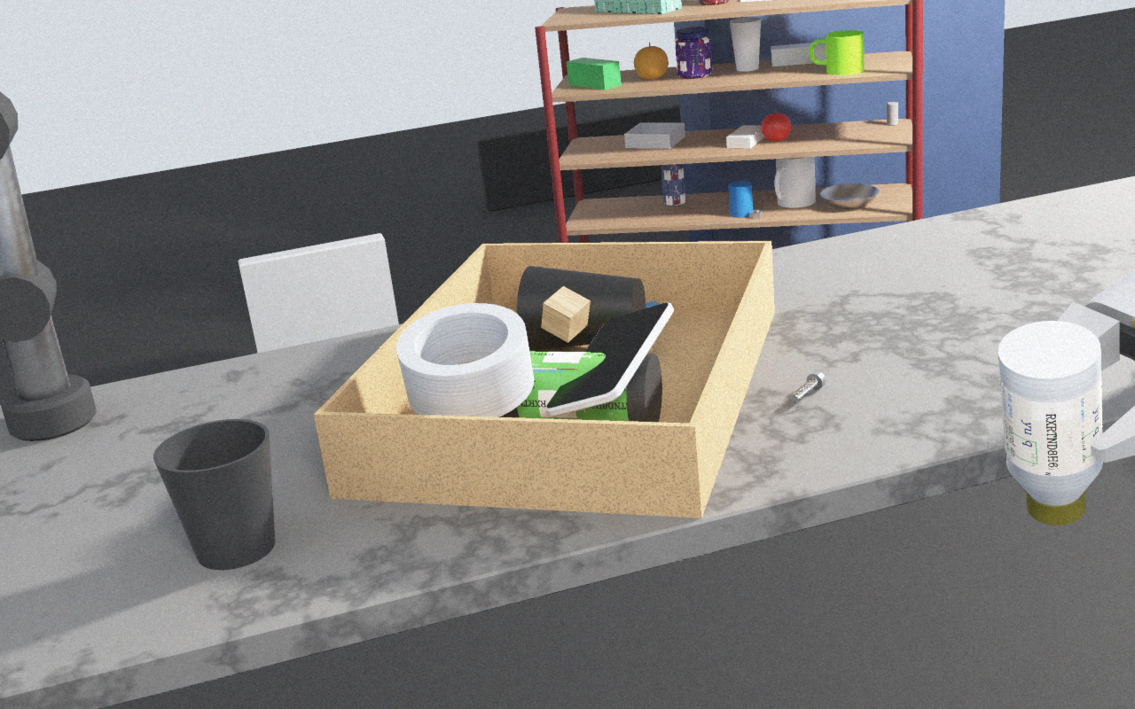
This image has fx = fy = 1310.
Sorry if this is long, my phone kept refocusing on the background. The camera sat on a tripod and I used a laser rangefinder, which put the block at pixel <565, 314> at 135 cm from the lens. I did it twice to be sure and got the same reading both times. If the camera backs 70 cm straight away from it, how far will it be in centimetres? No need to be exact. 205 cm
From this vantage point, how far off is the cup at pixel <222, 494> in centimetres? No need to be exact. 107 cm
